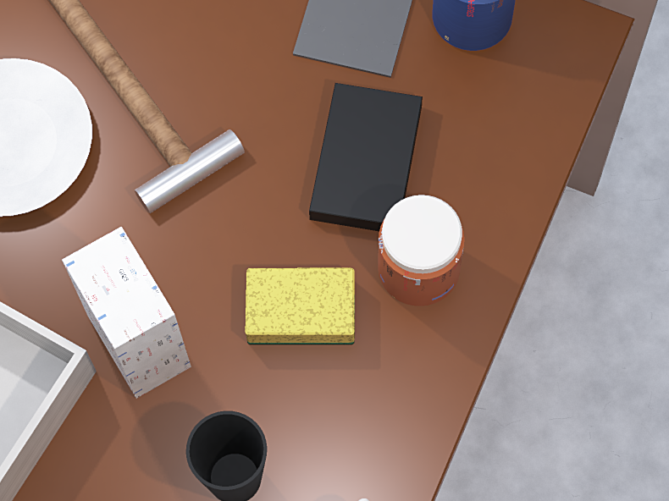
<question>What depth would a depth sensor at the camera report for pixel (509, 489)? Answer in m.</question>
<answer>2.24 meters</answer>
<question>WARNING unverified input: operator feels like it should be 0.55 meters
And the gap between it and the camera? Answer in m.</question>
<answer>2.24 meters</answer>
